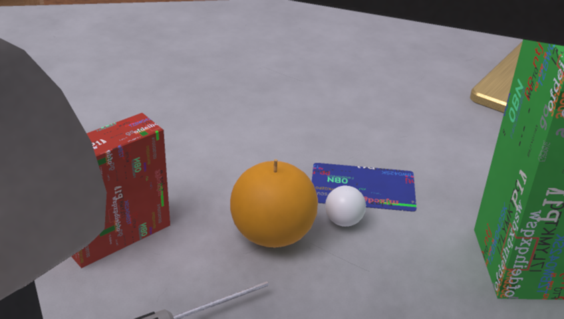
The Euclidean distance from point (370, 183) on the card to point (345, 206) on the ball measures 7 cm.
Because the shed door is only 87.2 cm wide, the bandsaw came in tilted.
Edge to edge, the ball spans 3 cm.
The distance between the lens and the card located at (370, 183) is 60.5 cm.
